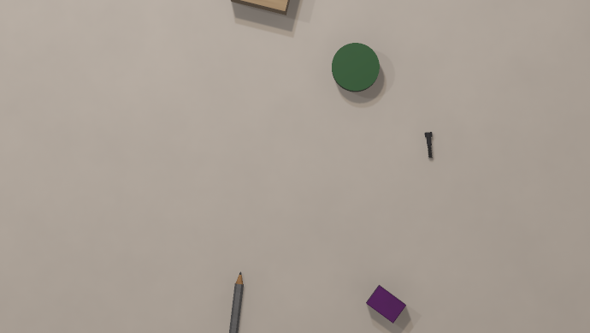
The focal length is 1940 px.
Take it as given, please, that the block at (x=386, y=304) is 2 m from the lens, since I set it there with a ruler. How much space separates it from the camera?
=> 2 m
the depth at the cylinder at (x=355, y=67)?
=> ~2 m
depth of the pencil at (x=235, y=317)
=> ~2.02 m
